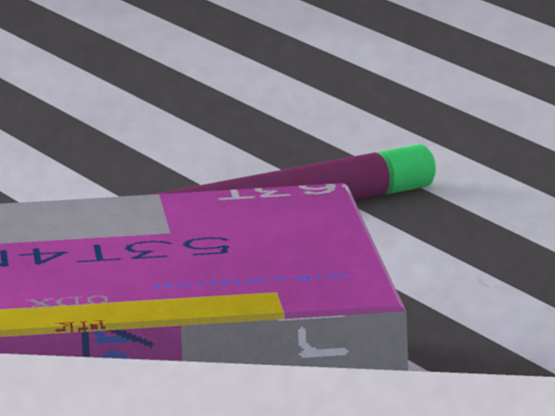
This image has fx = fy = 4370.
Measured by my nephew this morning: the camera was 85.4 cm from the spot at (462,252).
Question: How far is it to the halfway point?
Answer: Going by the figure you gave, it's 42.7 cm.

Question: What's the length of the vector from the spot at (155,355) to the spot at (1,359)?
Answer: I get 8.3 cm.

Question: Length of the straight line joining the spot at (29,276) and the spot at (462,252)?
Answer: I get 14.3 cm.

